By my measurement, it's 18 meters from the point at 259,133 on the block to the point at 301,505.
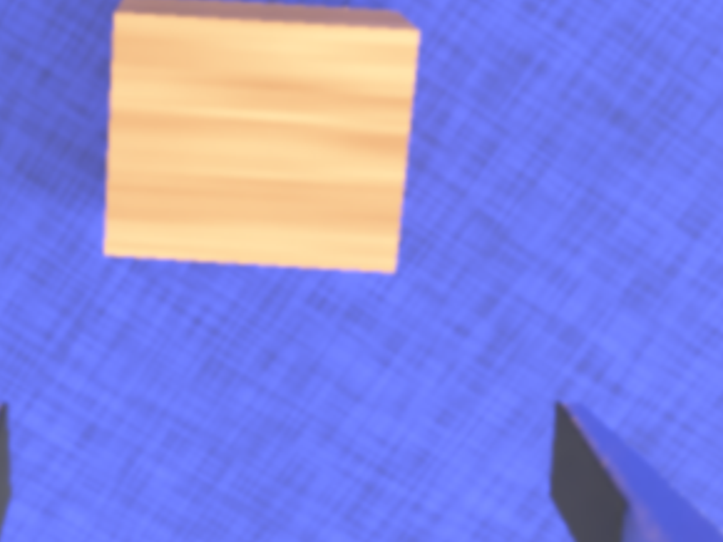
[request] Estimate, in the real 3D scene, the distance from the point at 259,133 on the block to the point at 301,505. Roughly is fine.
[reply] About 0.1 meters, going by the photo. Is 18 meters a typo?
